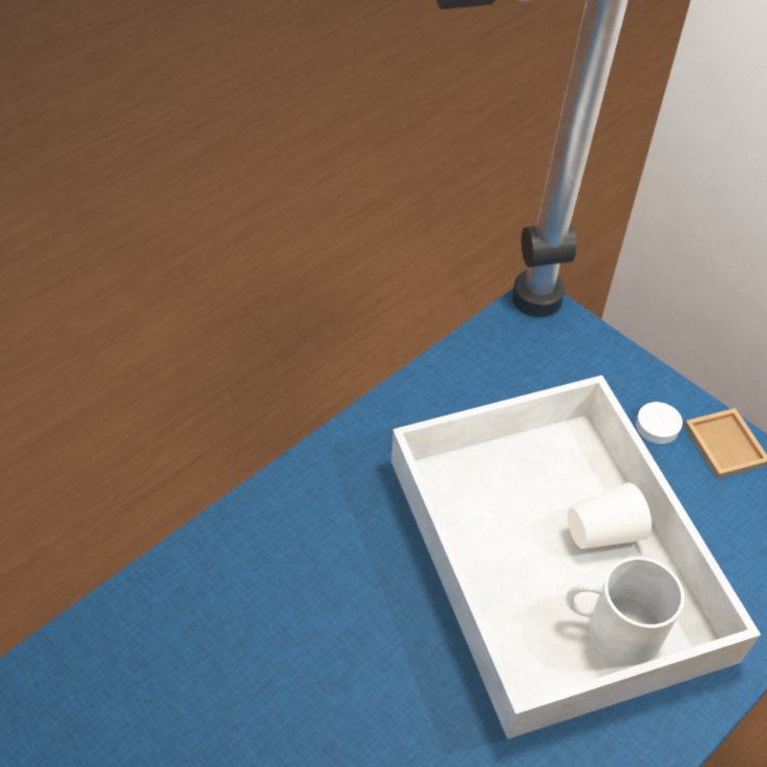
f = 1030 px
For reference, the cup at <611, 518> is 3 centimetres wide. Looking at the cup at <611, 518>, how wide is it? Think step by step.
Actual size = 3.0 cm (from the question)
Answer: 3.0 cm
